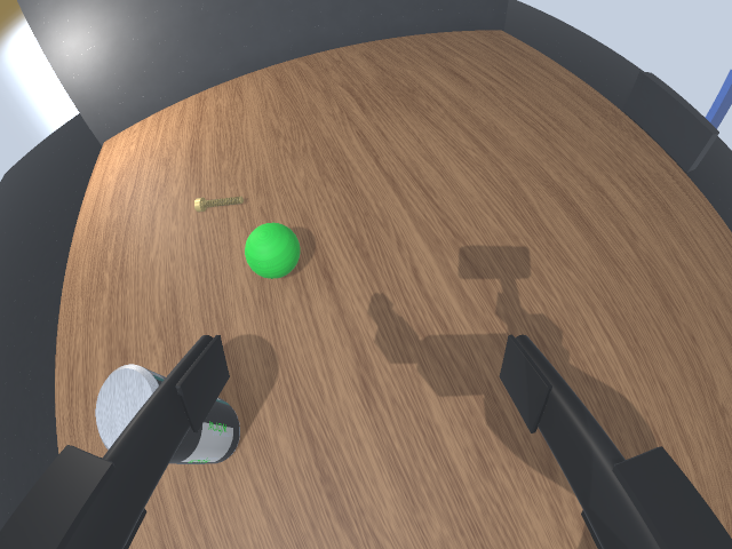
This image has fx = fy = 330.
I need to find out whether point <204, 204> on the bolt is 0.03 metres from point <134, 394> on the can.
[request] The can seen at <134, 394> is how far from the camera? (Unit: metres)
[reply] 0.16
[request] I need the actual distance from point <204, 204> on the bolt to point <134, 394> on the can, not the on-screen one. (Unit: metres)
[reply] 0.29
